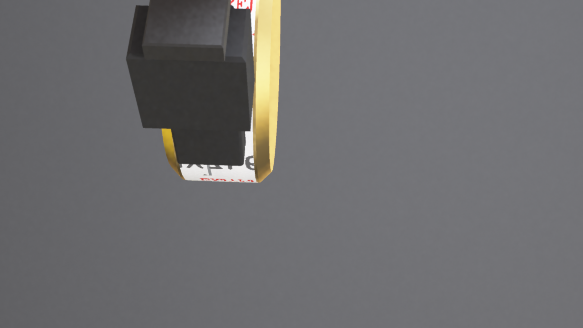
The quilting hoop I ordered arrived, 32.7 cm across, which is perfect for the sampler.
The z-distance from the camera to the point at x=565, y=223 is 58.3 cm.
